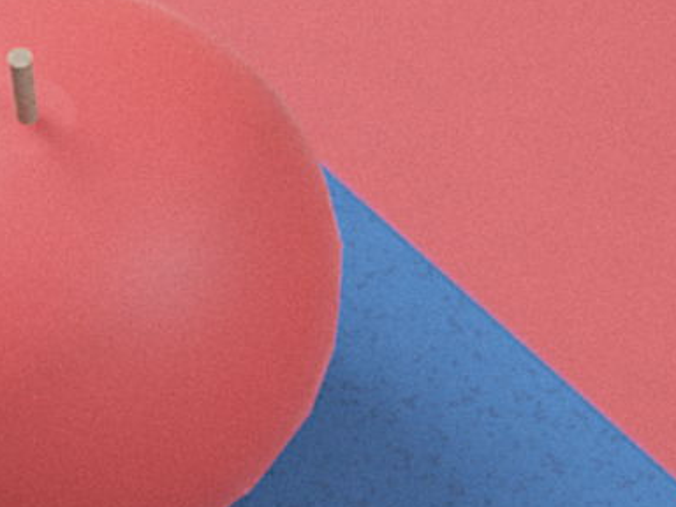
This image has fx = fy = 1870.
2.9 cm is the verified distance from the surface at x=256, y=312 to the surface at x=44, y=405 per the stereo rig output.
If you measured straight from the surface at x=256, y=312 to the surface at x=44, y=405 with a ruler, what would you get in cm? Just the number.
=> 2.9
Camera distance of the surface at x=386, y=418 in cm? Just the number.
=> 29.2
